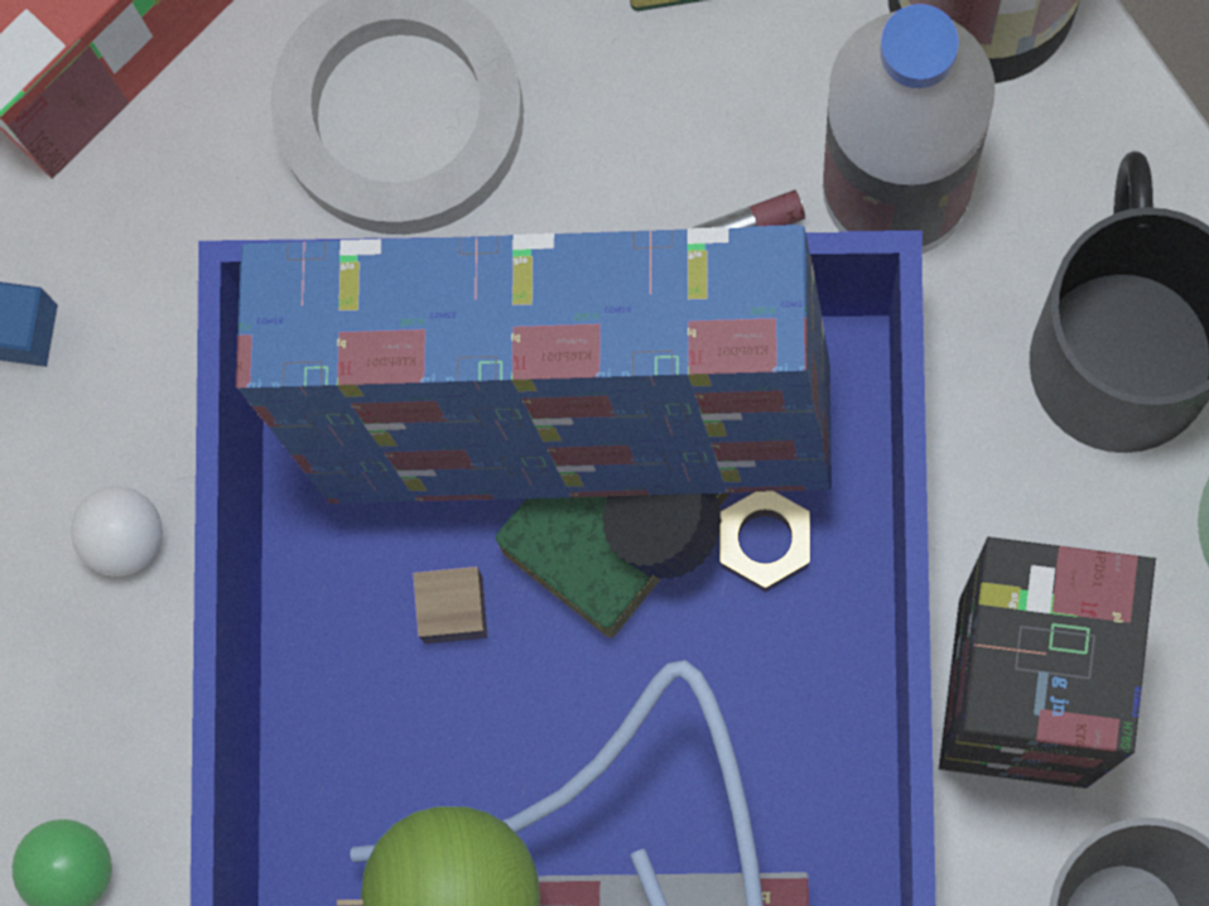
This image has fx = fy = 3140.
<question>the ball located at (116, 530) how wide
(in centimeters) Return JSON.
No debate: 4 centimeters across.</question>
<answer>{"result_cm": 4}</answer>
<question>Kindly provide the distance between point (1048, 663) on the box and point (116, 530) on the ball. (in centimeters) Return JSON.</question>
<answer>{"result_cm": 44}</answer>
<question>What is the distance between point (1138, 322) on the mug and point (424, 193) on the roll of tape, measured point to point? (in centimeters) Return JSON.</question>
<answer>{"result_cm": 34}</answer>
